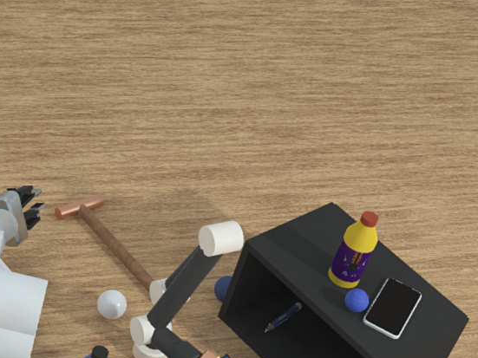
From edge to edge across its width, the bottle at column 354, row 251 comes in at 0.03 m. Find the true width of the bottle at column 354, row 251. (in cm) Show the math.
Actual size = 3.0 cm (as stated)
There's nothing to calculate: the width is 3.0 cm.
